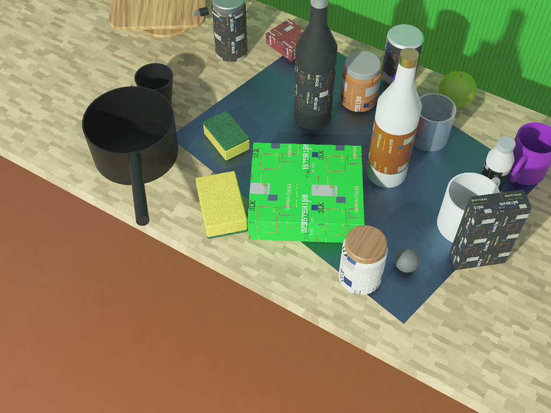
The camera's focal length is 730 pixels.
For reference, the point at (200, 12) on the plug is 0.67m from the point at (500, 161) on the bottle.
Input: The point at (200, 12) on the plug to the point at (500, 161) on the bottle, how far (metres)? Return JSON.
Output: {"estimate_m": 0.67}
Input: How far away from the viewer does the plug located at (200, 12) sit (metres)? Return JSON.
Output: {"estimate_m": 1.51}
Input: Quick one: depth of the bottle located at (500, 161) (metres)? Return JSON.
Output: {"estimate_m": 1.29}
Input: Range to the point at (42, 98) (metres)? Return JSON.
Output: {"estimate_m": 1.52}
